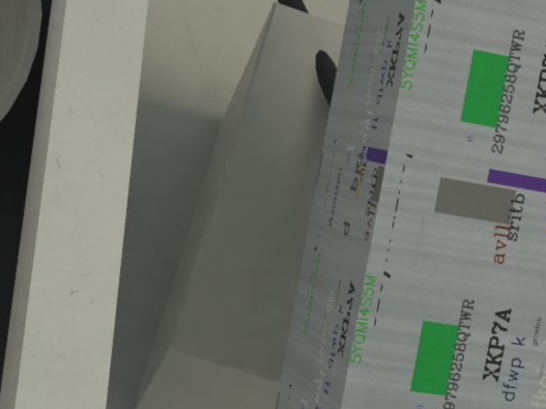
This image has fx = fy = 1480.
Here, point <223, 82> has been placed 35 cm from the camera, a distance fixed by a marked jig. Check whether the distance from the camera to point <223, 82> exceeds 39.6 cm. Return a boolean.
false
